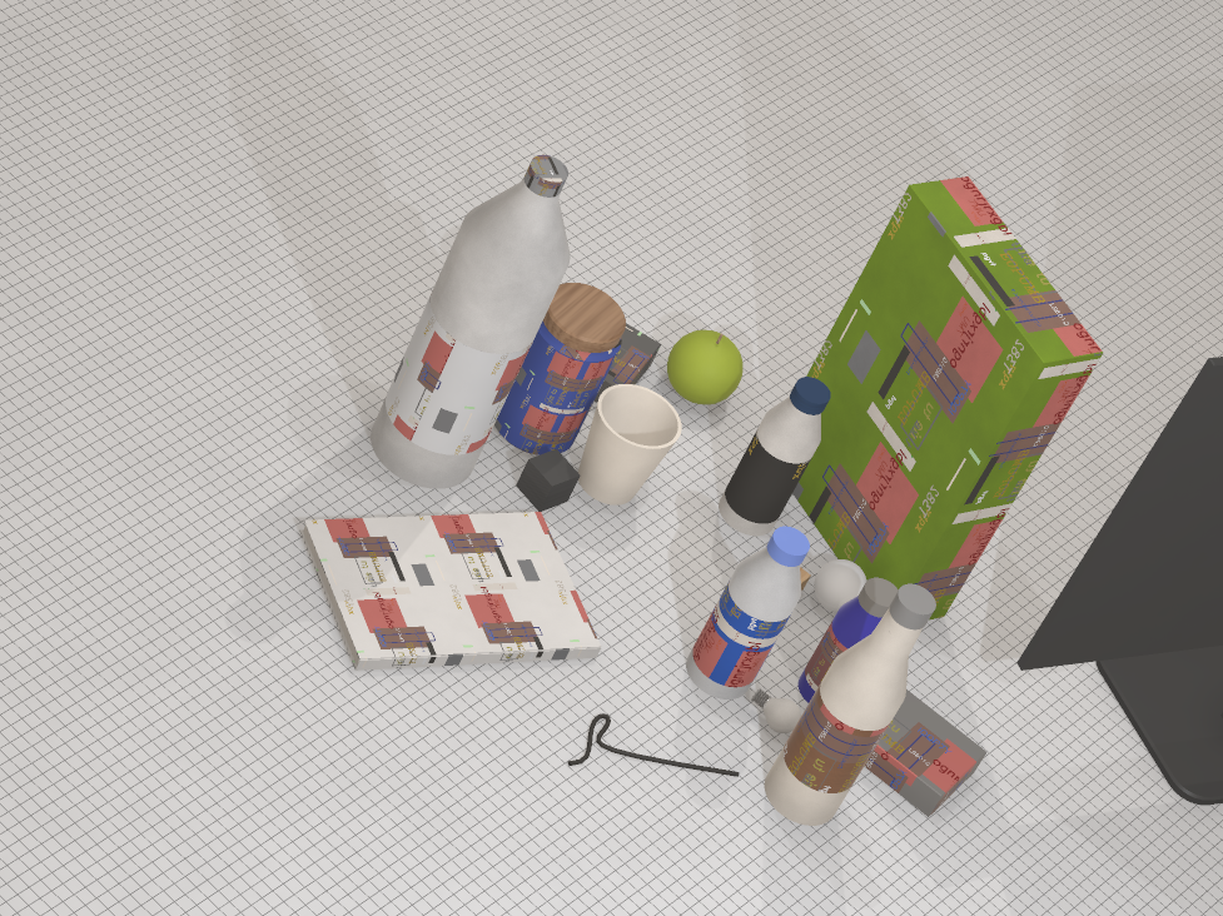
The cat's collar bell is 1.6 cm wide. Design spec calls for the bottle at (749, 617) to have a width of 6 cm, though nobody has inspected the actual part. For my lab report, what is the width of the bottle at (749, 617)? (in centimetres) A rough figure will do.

5

